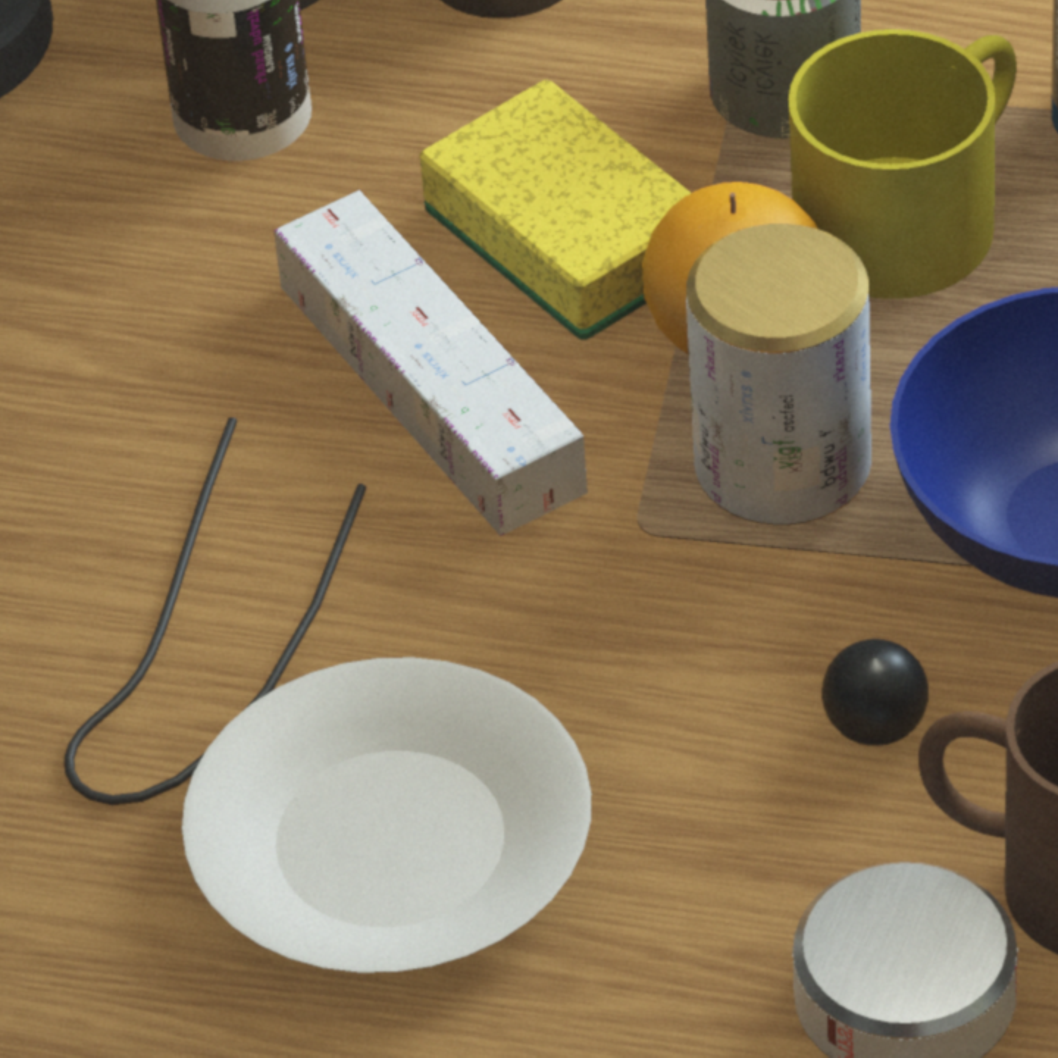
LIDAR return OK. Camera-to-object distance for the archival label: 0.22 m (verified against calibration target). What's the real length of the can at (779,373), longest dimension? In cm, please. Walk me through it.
Depth ≈ 223.7 cm
Edges: (776, 223), (781, 523)
Size in the image = √((781 − 776)² + (523 − 223)²) = 300 px
Focal length ≈ 5460 px
Real size = depth × size in the image / focal length = 223.7 × 300 / 5460 = 12.3 cm
